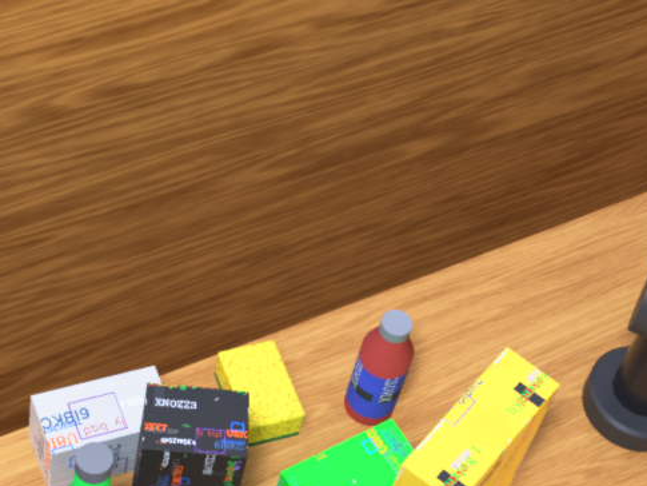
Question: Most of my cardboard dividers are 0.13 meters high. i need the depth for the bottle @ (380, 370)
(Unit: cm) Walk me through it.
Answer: Actual size ~ 5.1 cm
Edges: (356, 359), (405, 375)
Apparent size = sqrt((405 - 356)**2 + (375 - 359)**2) = 52 px
Focal length ~ 1740 px
Distance from the camera = focal length * actual size / apparent size = 1740 * 5.1 / 52 = 170.7 cm
